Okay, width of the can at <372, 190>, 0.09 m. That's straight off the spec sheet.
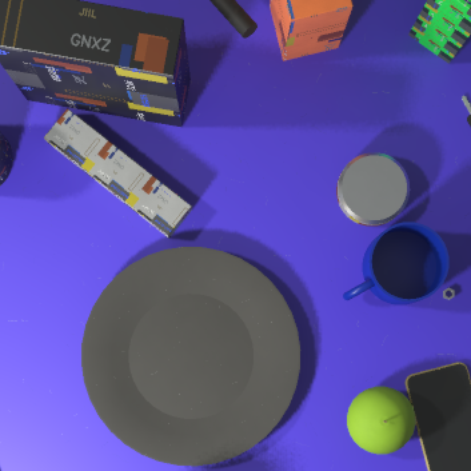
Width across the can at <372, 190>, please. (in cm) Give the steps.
Real size ≈ 9.0 cm (your figure)
No estimate is needed, so the answer is 9.0 cm.
